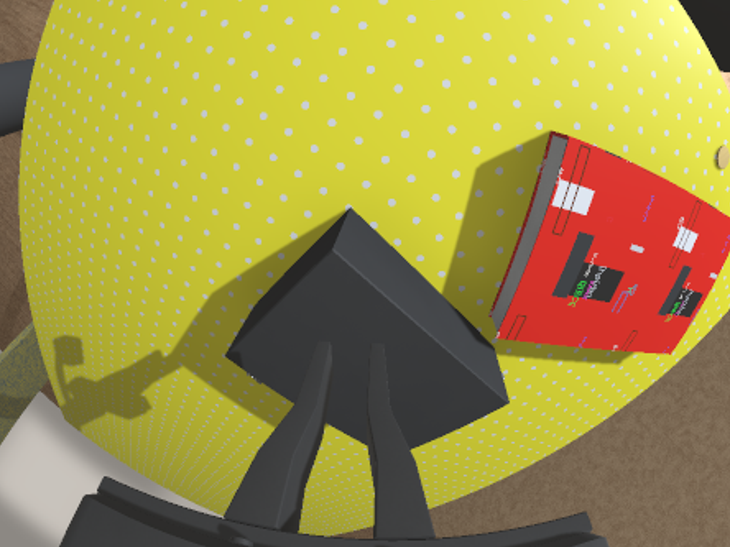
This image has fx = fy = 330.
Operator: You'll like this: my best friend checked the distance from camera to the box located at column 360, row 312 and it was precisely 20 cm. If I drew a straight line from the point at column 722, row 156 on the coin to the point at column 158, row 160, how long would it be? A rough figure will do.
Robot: about 53 cm
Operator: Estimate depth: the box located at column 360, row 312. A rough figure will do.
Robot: 20 cm
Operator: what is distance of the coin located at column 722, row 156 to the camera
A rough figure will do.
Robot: about 16 cm
